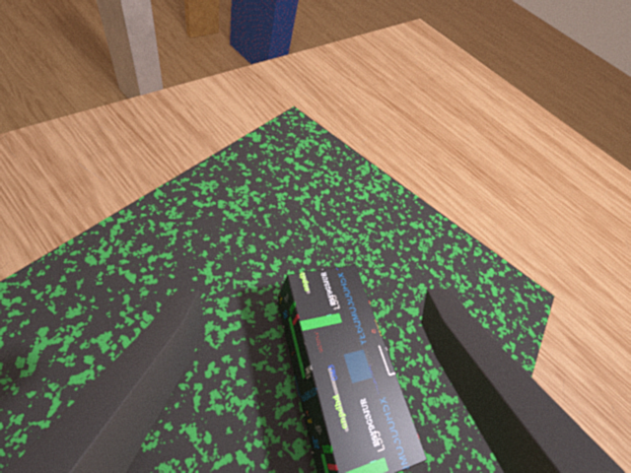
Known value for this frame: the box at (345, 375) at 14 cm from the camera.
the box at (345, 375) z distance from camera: 14 cm
